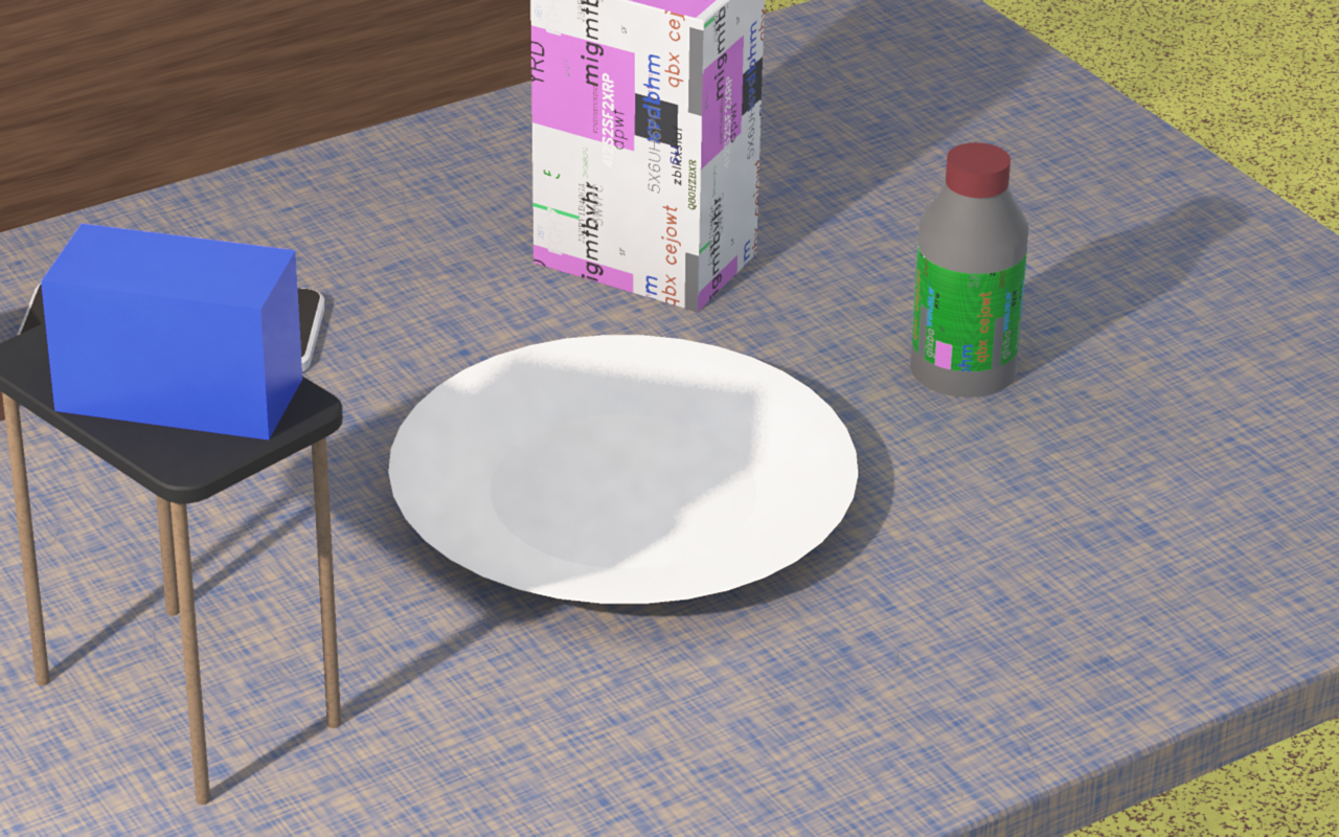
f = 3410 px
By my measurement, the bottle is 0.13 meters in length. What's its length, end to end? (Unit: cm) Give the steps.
True span = 13.0 cm (from the question)
Answer: 13.0 cm
